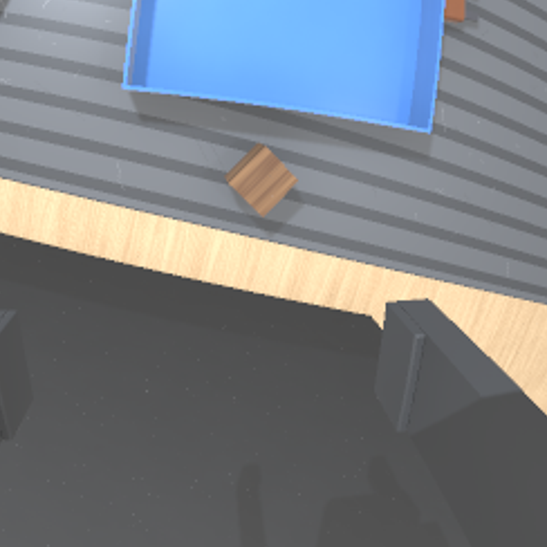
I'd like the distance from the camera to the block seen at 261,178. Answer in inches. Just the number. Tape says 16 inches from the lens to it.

16

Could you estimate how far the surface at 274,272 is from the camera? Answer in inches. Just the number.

57.9

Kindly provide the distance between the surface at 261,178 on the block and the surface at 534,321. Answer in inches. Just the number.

67.2

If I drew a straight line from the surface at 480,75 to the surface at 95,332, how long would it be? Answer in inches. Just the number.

32.3

